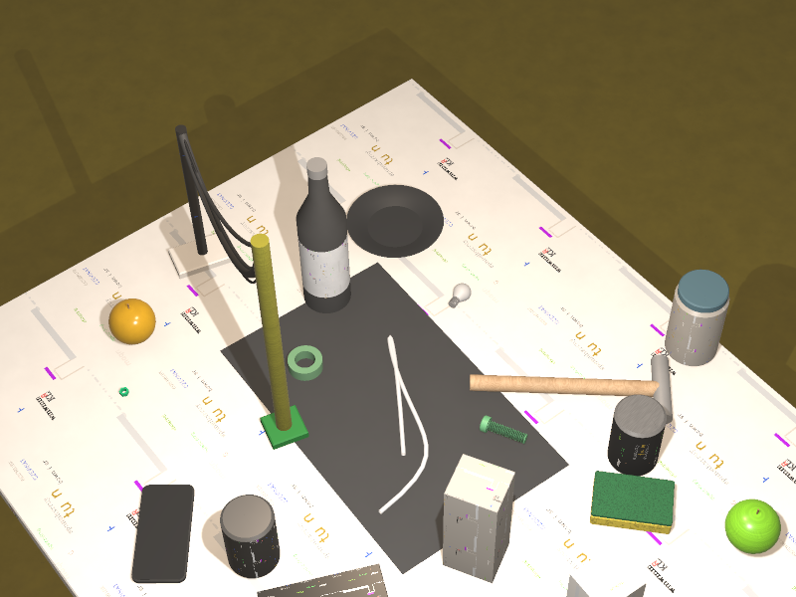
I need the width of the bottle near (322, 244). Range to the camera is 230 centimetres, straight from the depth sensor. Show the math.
Depth = 230.0 cm (your figure)
Edges: (297, 237), (346, 233)
Size in pixels = √((346 − 297)² + (237 − 233)²) = 49 px
Focal length ≈ 1500 px
Physical size = depth × size in pixels / focal length = 230.0 × 49 / 1500 = 7.5 cm
